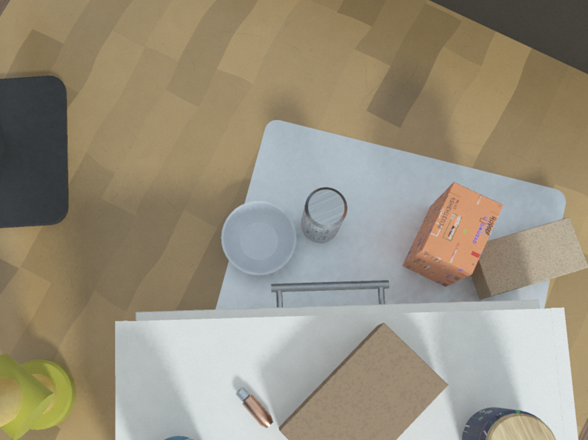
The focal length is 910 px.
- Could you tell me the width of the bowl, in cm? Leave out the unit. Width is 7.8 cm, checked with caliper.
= 7.8
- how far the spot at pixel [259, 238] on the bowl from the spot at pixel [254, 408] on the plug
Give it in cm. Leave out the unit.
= 22.1
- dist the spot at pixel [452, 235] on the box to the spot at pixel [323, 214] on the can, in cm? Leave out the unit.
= 12
